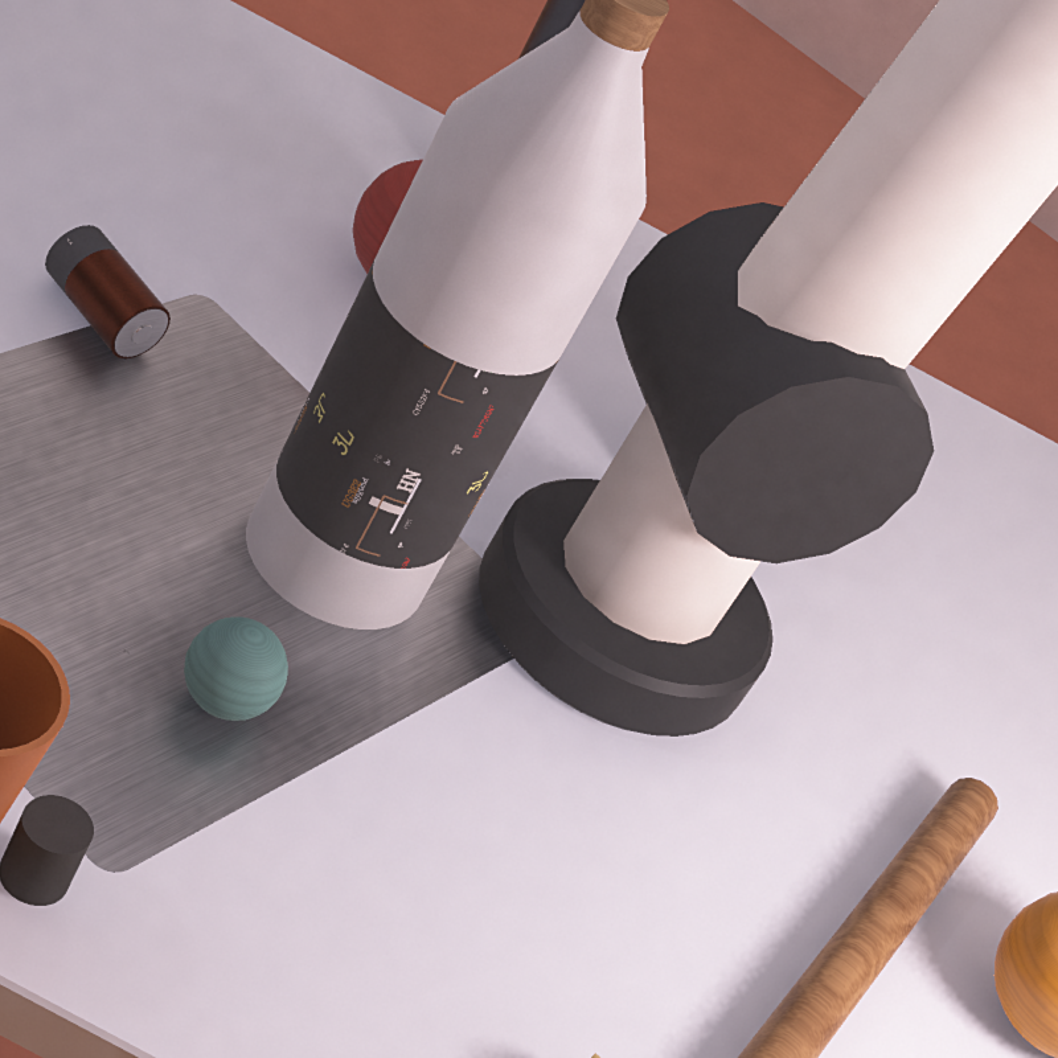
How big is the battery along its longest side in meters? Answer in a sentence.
That's around 0.069 metres.
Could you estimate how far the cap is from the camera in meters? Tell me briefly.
Somewhere near 0.843 metres.
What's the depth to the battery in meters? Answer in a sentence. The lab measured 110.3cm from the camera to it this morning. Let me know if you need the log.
The depth is 1.103 metres.
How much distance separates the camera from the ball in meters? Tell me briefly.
0.942 metres from the camera.
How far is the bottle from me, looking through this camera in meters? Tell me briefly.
Depth: 0.933 metres.
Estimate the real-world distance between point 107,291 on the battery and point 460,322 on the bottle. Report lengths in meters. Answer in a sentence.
I get 0.237 metres.
